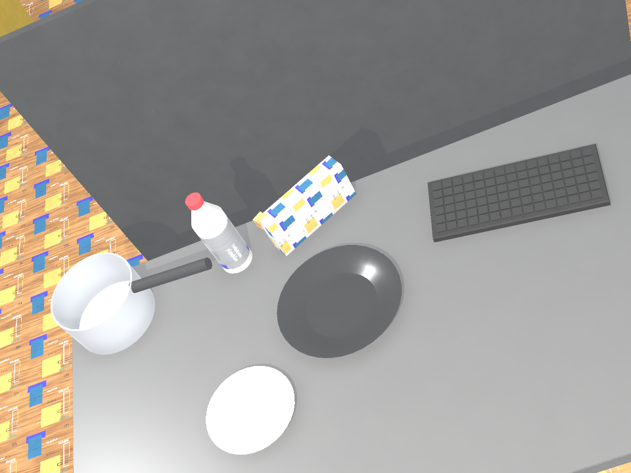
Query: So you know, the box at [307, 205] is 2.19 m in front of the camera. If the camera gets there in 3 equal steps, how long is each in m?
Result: 0.73 m.
